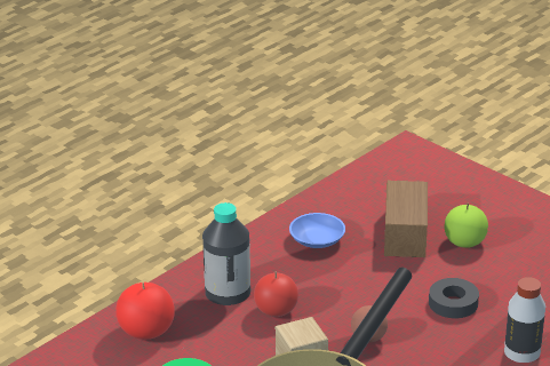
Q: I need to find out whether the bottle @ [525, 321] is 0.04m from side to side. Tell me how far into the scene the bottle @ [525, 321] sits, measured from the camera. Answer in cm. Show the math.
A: Real size ≈ 4.6 cm
Edge pixels: (508, 318), (543, 321)
Size in pixels = √((543 - 508)² + (321 - 318)²) = 35 px
Focal length ≈ 1640 px
Distance from the camera = focal length · real size / size in pixels = 1640 · 4.6 / 35 = 215.5 cm
